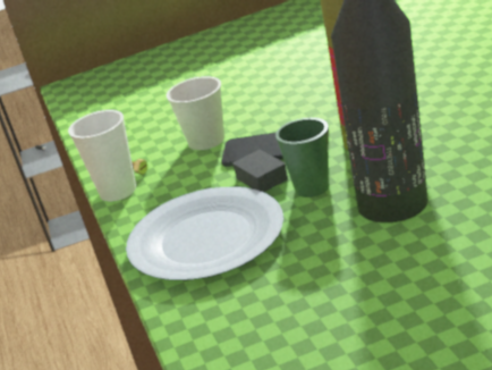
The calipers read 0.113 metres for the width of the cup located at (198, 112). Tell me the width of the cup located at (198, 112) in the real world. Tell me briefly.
0.113 metres wide.
